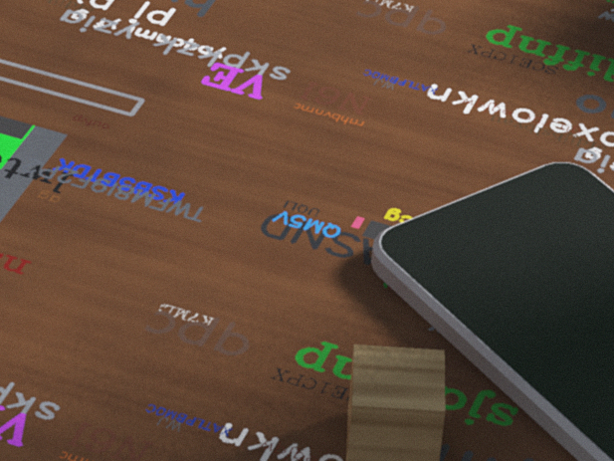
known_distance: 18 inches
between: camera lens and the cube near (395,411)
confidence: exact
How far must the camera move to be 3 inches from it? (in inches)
15 inches

